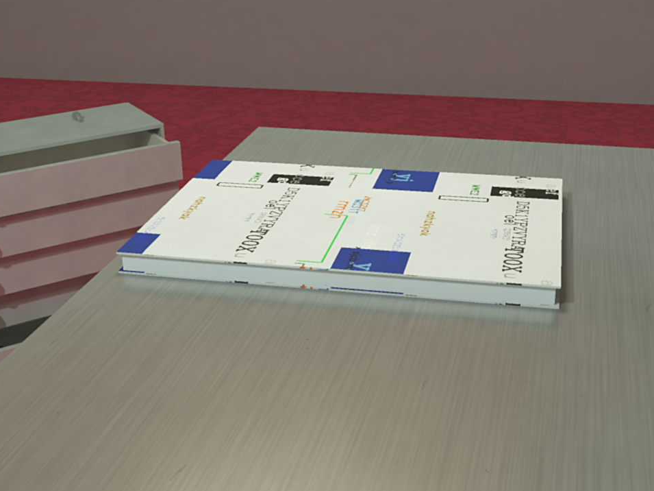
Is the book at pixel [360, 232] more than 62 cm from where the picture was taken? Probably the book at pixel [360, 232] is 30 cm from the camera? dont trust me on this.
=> no
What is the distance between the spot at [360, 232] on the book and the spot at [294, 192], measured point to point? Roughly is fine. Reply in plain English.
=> 7 cm or so.
